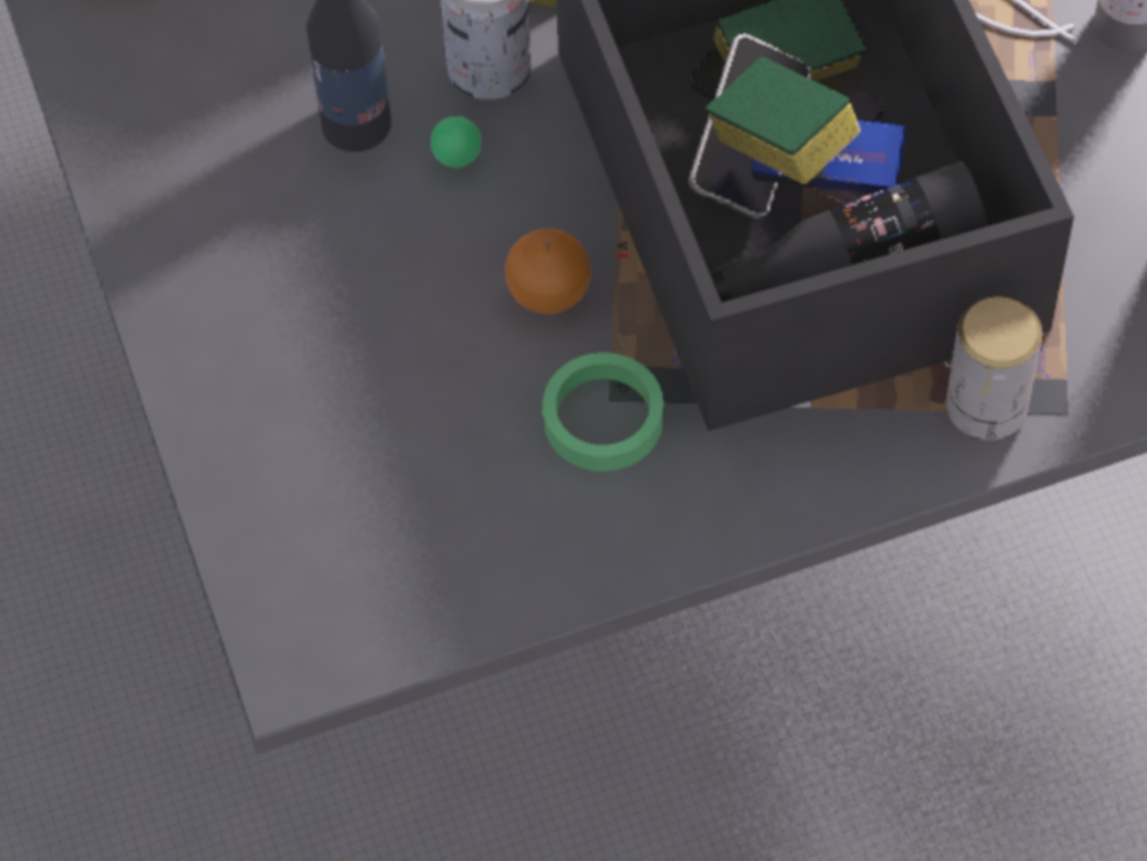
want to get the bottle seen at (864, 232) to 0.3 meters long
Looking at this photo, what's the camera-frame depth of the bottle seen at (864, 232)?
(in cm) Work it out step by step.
Actual size ~ 22.4 cm
Edges: (712, 281), (977, 193)
Apparent size = sqrt((977 - 712)**2 + (281 - 193)**2) = 279 px
Focal length ~ 3170 px
Depth = focal length * actual size / apparent size = 3170 * 22.4 / 279 = 254.5 cm
